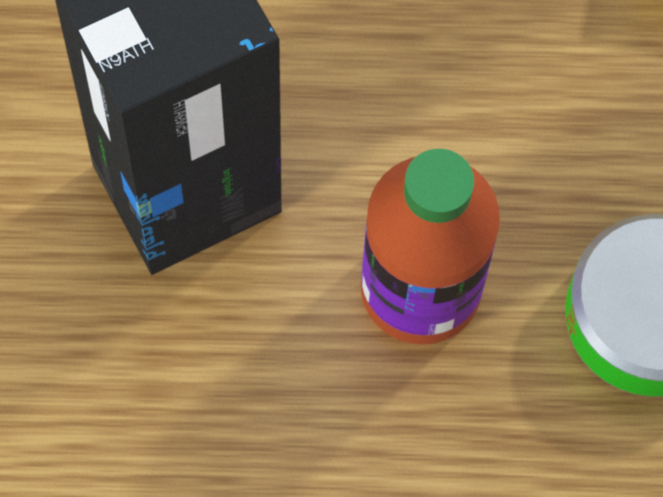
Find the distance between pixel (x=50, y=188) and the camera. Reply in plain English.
Approximately 106.2 centimetres.
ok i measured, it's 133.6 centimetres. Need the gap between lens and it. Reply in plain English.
You said it's 133.6 centimetres.
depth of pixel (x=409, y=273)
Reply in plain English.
The camera is 119.1 centimetres from pixel (x=409, y=273).
